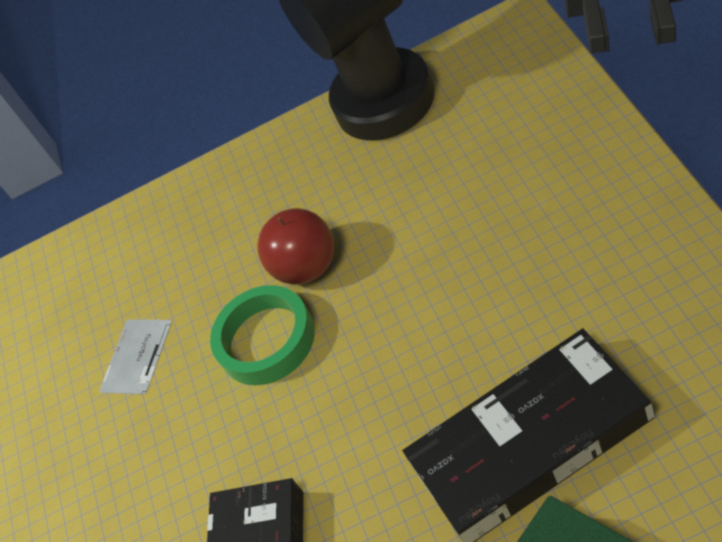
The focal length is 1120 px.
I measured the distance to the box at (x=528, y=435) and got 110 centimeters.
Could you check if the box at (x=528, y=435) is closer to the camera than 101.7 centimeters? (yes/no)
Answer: no
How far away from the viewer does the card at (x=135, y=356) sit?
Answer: 137.1 centimeters
